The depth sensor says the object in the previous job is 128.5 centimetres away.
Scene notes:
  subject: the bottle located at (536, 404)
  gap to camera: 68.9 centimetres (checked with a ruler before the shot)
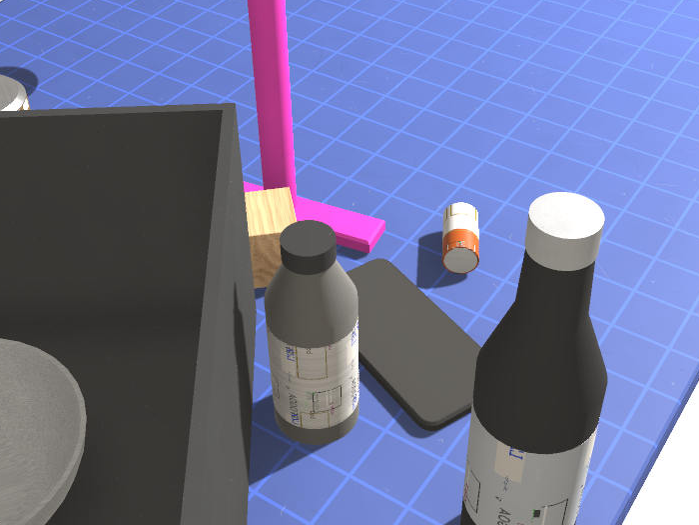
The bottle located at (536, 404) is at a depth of 68.9 centimetres.
